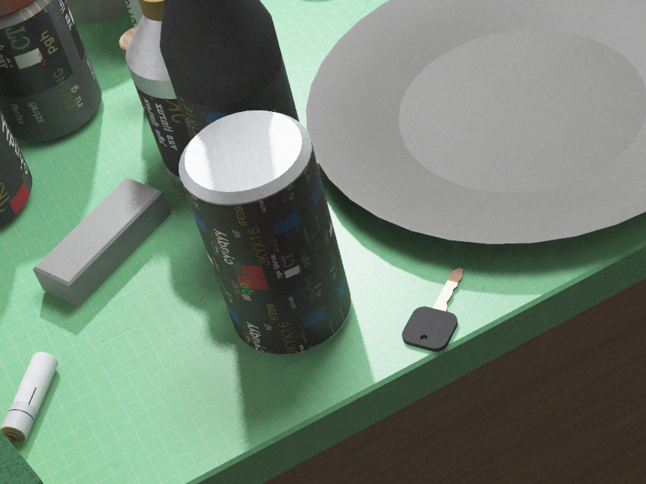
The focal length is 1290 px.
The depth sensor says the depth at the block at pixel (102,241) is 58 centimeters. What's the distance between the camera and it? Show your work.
Distance ≈ 58.0 cm (given)
There's nothing to calculate: the depth is 58.0 cm.
